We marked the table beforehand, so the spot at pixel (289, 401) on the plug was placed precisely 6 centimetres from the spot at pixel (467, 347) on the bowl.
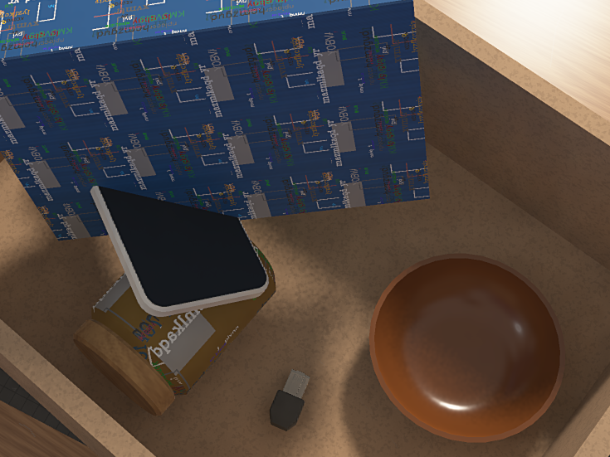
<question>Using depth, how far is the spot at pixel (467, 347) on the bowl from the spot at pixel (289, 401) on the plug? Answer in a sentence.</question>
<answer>You said it's 6 centimetres.</answer>
